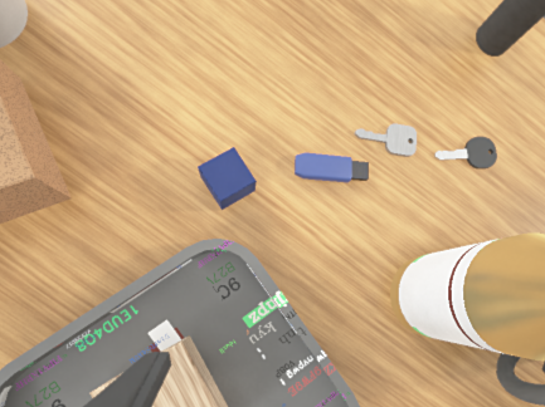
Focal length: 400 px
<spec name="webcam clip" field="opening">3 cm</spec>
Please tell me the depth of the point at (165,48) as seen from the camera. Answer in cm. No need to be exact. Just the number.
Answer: 28
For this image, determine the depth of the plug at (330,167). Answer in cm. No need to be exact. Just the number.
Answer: 26
